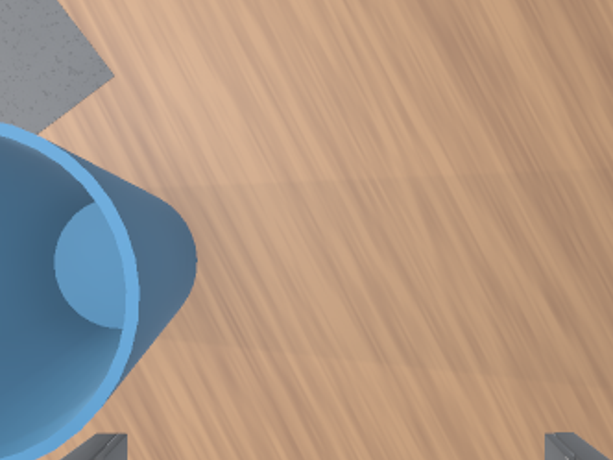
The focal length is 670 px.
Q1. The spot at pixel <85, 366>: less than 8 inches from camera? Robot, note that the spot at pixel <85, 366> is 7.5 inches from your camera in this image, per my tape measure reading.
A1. yes

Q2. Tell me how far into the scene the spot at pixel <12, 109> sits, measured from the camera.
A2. It's 9.1 inches away.

